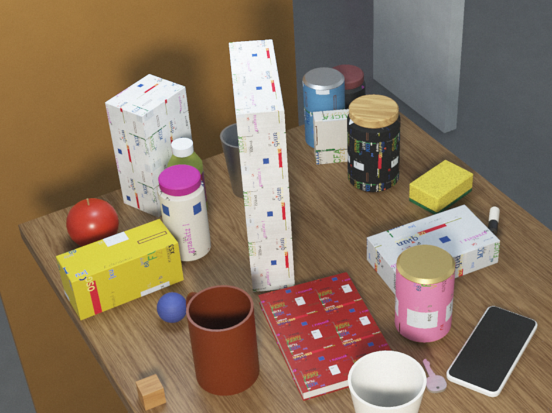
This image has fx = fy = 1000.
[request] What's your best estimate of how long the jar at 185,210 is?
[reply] Approx. 138 millimeters
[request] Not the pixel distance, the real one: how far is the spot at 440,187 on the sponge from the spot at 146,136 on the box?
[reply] Approx. 434 millimeters
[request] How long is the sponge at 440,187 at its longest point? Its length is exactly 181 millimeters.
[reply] 181 millimeters
